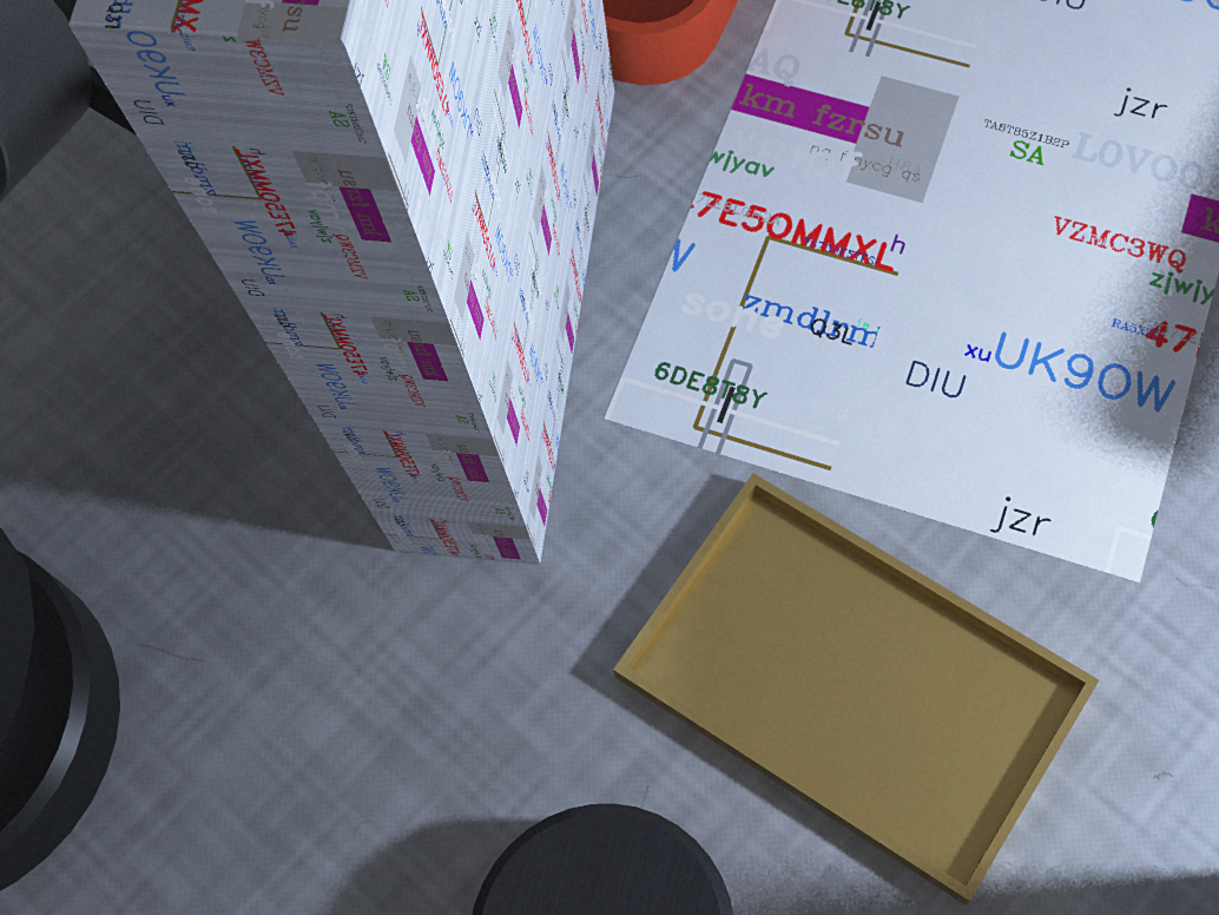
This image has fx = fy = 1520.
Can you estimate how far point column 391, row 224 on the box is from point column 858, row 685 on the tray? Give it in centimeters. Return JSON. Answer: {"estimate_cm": 26.1}
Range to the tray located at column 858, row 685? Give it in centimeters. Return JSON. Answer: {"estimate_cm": 54.1}
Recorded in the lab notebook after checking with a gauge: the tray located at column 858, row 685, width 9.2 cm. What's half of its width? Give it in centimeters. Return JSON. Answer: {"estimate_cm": 4.6}
